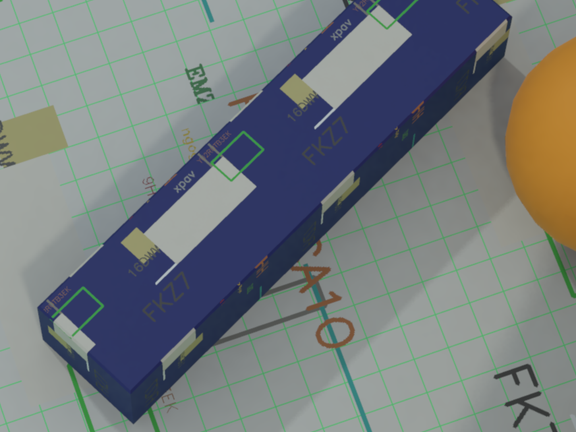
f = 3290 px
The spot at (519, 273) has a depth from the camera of 112 cm.
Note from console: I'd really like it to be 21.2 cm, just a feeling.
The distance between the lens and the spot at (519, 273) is 112 cm.
